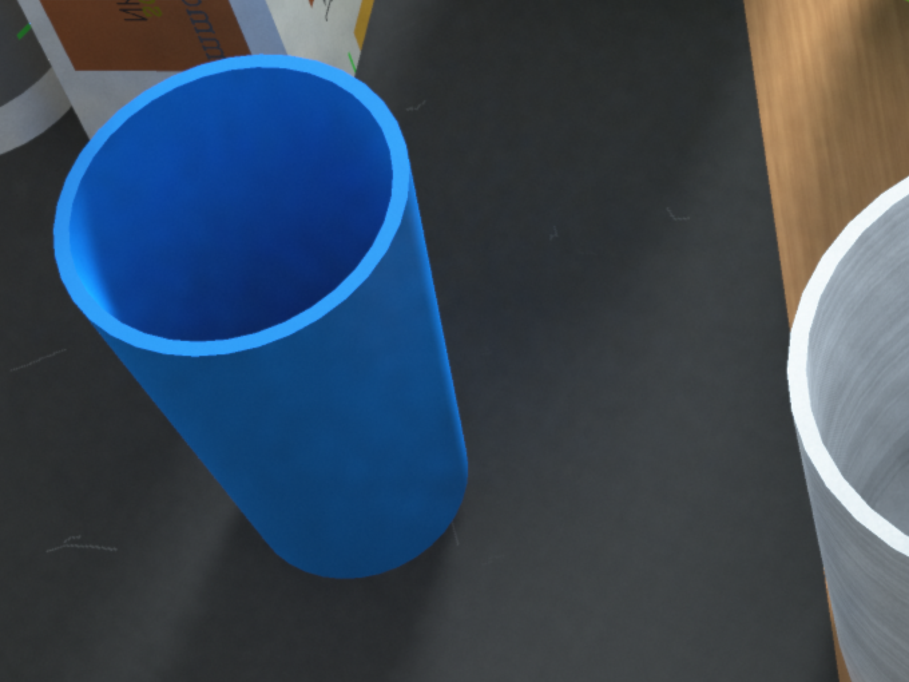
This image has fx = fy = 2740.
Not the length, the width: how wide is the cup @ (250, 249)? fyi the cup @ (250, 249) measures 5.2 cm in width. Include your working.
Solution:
Physical span ≈ 5.2 cm (as stated)
Answer: 5.2 cm
